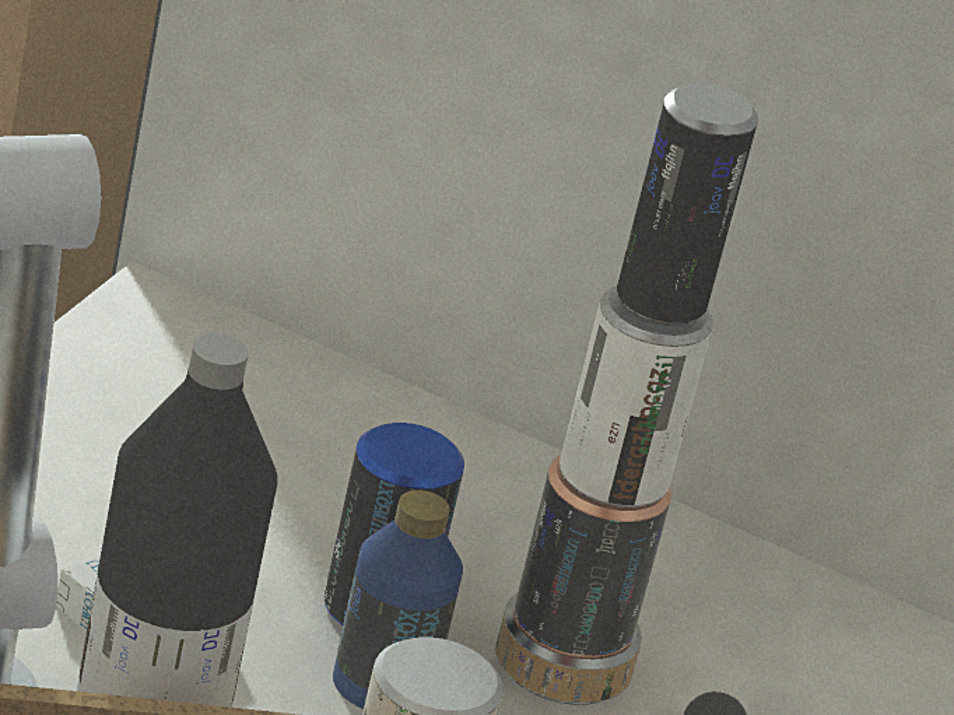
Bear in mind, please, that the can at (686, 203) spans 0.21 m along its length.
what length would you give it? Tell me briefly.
0.21 m end to end.

